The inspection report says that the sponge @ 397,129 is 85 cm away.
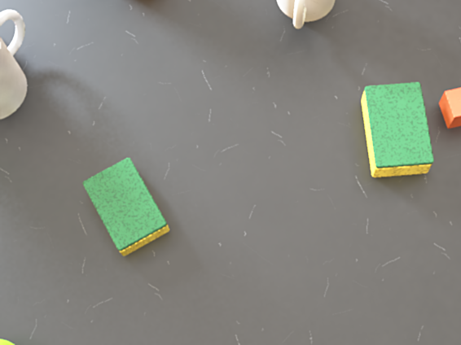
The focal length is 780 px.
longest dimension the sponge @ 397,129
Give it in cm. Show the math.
Distance ≈ 85.0 cm (your figure)
Opposite edges: (391, 84), (403, 174)
Size in pixels = √((403 - 391)² + (174 - 84)²) = 91 px
Physical size = distance × size in pixels / focal length = 85.0 × 91 / 780 = 9.9 cm
